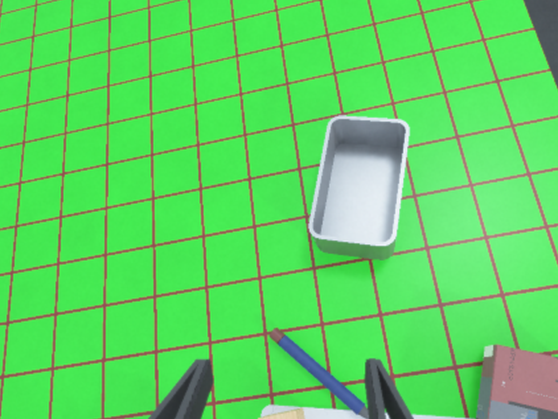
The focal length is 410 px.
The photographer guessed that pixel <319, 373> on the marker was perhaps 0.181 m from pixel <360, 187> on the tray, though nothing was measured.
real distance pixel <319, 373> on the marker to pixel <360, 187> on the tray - 0.185 m
